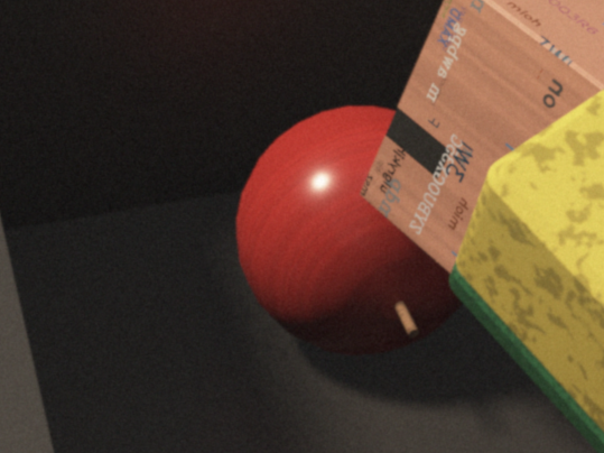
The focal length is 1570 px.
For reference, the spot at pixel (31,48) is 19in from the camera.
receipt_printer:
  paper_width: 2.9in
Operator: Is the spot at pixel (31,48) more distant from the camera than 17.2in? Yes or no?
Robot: yes
